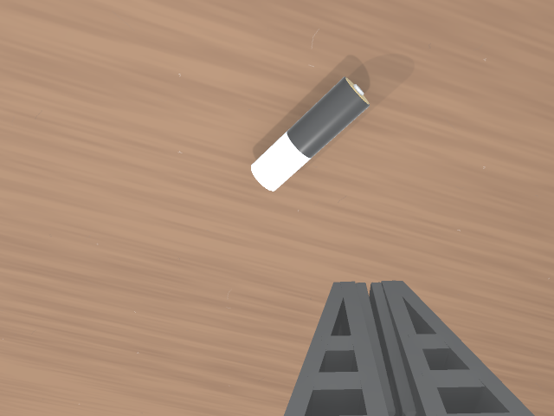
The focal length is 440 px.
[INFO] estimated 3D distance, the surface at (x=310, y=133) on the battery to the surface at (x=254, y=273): 4.2 in.
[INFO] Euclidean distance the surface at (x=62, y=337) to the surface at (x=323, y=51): 10.3 in.
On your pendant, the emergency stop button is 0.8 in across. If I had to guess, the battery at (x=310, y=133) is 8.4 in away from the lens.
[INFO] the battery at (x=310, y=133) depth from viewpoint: 8.3 in.
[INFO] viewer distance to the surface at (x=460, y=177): 9.5 in.
